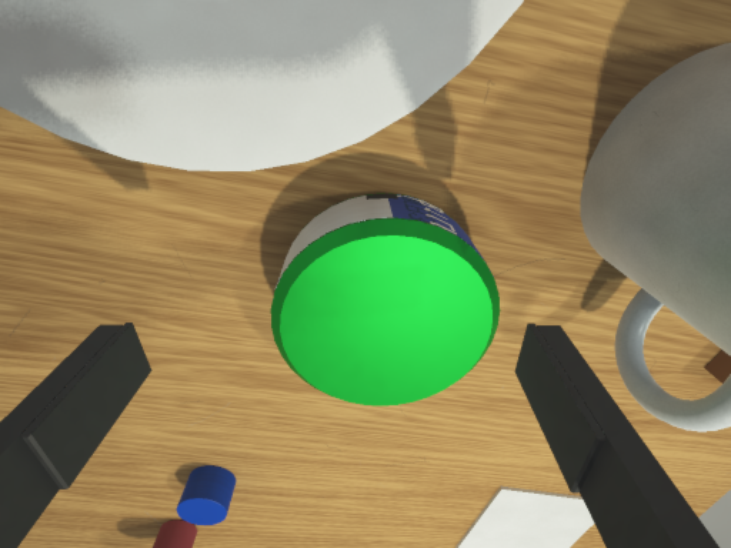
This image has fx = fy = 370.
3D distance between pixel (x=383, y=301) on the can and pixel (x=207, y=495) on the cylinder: 17.1 cm.
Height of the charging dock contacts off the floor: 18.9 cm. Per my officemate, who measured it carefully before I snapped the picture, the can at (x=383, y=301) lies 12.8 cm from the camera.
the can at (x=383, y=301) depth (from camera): 12.8 cm.
